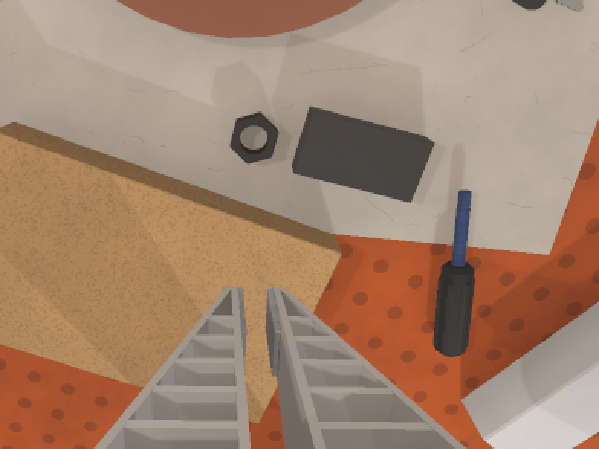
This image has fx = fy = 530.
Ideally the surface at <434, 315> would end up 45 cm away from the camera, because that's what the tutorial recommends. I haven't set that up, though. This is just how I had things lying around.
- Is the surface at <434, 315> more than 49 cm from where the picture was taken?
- No.
